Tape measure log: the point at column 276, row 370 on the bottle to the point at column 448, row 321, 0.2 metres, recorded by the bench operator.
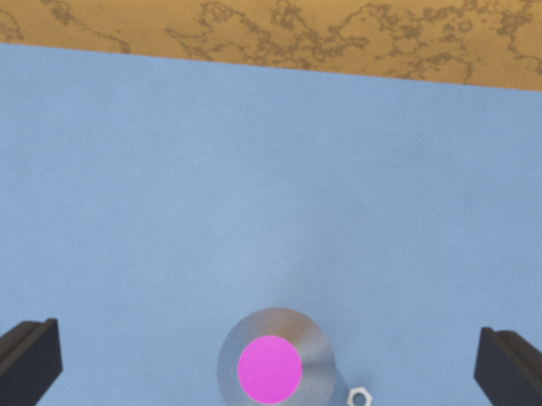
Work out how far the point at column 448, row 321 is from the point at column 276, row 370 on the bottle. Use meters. 0.2
